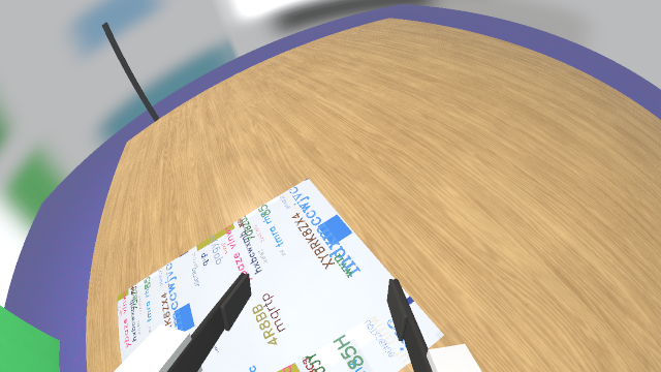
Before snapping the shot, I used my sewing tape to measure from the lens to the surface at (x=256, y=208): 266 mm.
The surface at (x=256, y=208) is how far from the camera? 266 mm from the camera.
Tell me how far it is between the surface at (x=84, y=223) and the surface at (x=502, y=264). I get 2790 mm.
